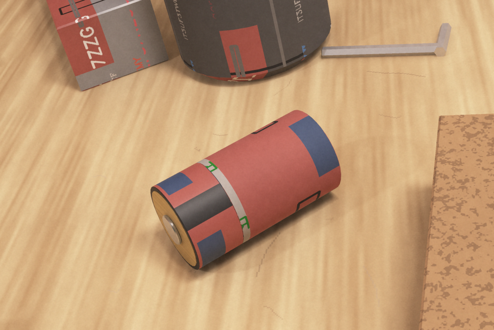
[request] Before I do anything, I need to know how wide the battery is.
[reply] around 3.2 centimeters
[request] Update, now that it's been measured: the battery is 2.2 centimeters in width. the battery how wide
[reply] 2.2 centimeters
